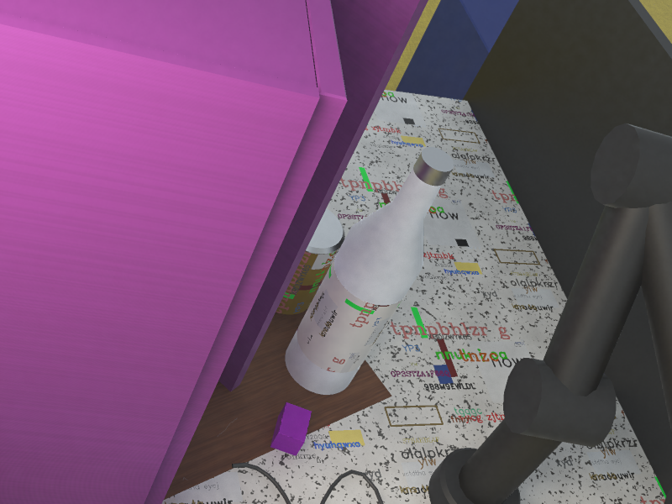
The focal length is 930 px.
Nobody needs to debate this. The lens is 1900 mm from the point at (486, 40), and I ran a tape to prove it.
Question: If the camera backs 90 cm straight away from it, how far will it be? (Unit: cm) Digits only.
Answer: 280

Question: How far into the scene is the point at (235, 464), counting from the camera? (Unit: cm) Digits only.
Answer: 67.9

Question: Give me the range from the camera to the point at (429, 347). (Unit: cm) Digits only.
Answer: 83.3

